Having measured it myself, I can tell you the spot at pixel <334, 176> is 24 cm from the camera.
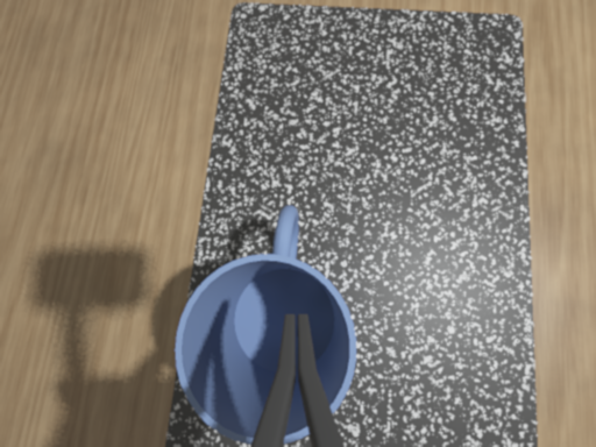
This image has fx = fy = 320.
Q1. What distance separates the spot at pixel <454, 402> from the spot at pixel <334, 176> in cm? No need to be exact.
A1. Straight line: 17 cm.

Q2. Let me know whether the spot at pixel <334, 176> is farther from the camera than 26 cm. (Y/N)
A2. N.

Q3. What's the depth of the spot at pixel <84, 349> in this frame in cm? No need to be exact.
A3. That's 23 cm.

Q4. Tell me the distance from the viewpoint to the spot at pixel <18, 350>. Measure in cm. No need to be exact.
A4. Depth: 23 cm.

